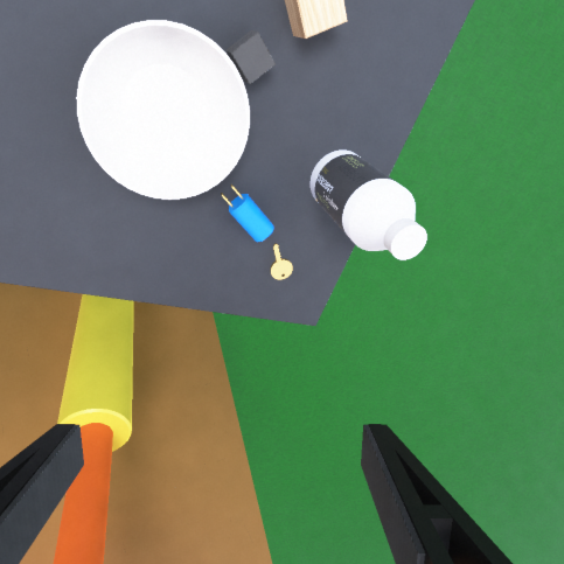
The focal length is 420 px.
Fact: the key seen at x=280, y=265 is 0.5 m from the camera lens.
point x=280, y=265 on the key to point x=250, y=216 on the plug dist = 0.09 m
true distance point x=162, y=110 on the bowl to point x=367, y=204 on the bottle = 0.2 m
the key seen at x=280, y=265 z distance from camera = 0.5 m
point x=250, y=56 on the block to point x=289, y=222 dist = 0.18 m
